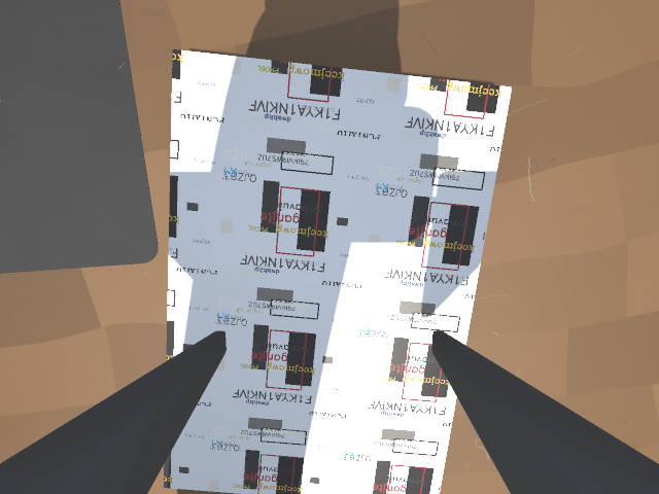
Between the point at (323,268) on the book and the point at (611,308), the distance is 17cm.
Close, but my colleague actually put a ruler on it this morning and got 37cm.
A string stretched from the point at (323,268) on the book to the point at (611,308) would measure 37cm.
